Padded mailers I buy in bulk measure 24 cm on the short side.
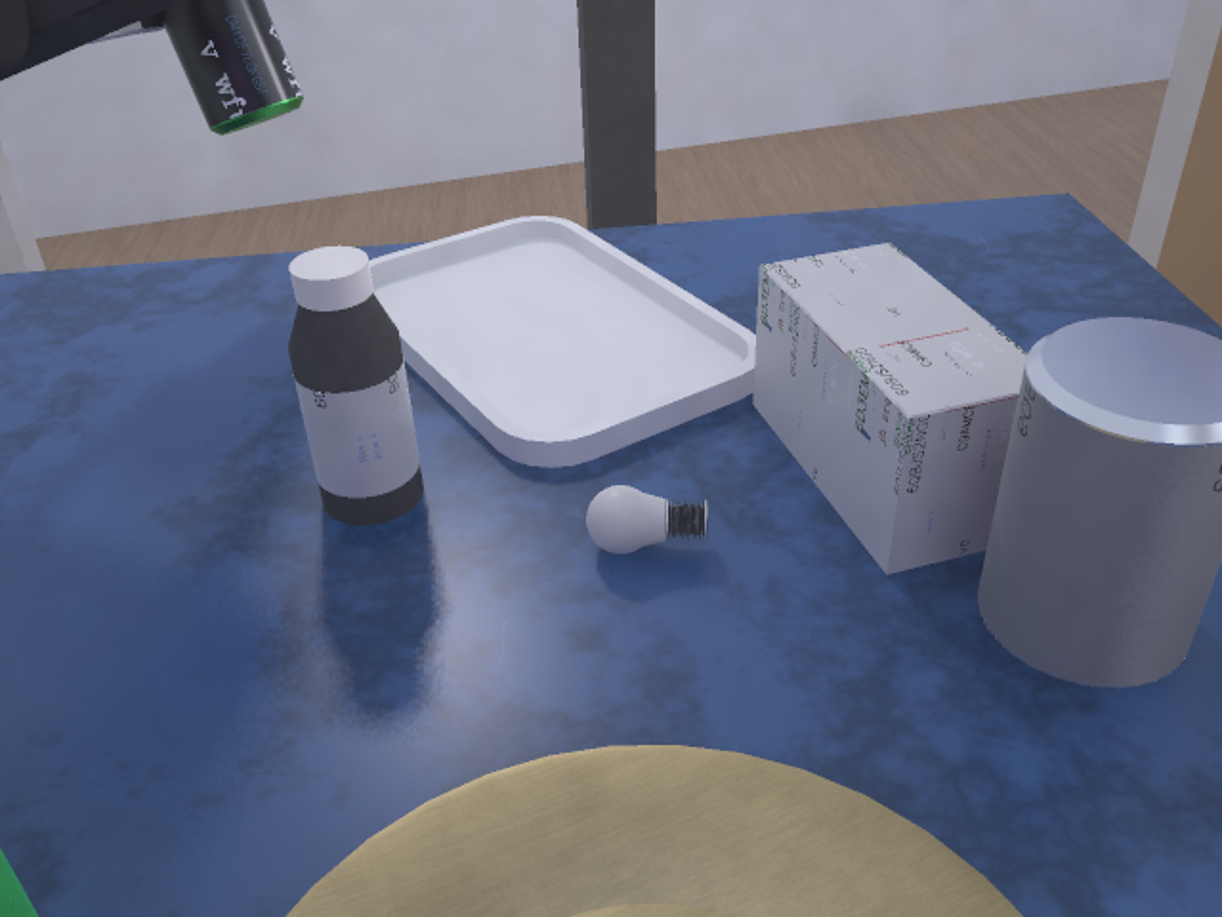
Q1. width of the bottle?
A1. 4 cm.

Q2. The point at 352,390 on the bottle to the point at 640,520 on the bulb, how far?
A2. 12 cm.

